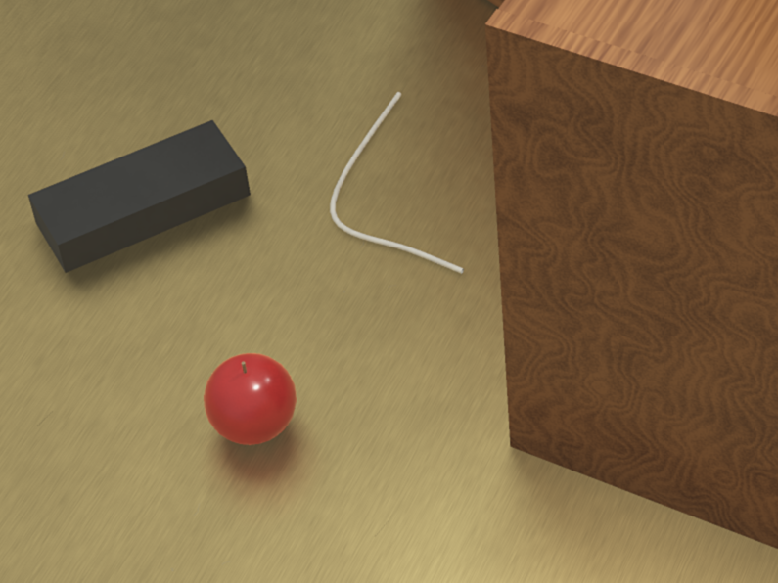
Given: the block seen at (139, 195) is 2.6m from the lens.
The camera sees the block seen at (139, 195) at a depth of 2.6m.
